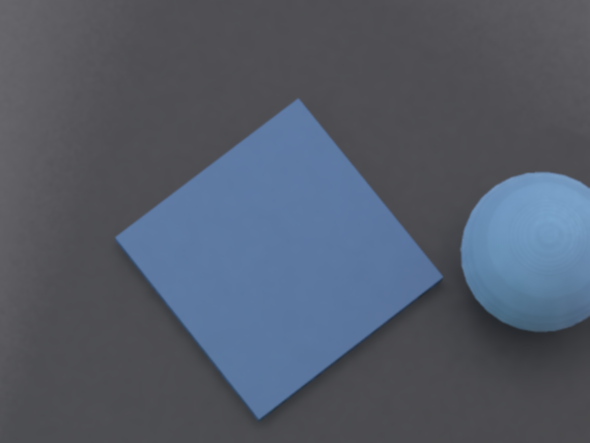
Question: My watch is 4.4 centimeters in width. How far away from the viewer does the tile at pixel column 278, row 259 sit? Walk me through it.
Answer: Physical size ≈ 5.4 cm
Opposite edges: (187, 331), (370, 186)
Apparent size = sqrt((370 - 187)^2 + (331 - 186)^2) = 233 px
Focal length ≈ 3170 px
Distance from the camera = focal length * physical size / apparent size = 3170 * 5.4 / 233 = 73.5 cm
